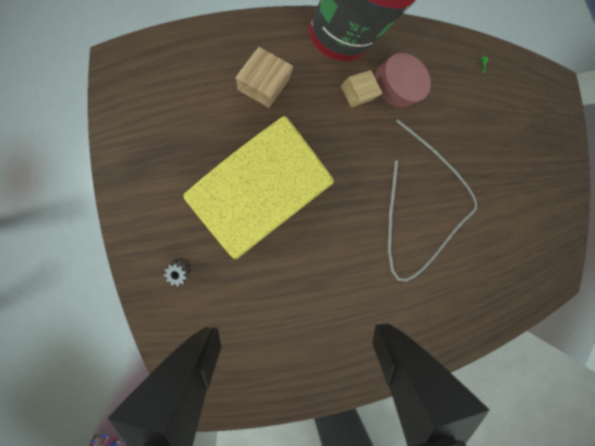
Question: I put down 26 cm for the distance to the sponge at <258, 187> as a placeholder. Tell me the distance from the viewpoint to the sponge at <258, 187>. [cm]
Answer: 23 cm

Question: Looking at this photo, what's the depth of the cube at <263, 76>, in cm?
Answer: 21 cm

